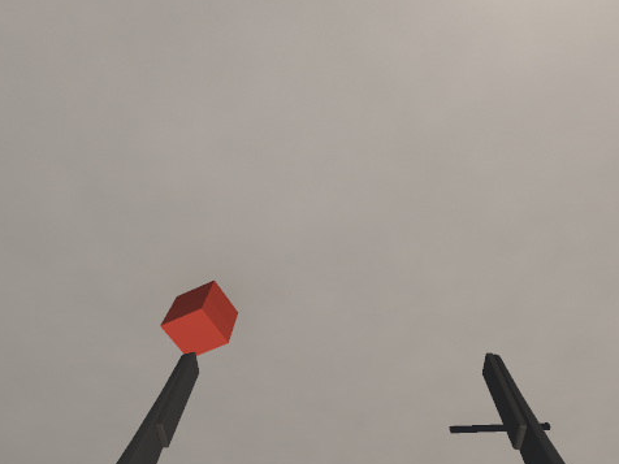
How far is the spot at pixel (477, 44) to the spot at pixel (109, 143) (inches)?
around 7 in
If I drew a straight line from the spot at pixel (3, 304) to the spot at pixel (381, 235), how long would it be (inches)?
around 9 in
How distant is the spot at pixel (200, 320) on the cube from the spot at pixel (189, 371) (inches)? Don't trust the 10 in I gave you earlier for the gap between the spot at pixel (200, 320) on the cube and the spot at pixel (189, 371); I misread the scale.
around 3 in
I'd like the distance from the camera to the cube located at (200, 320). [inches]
around 8 in
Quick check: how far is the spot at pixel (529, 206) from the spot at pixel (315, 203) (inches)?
around 4 in
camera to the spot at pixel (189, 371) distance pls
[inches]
around 6 in
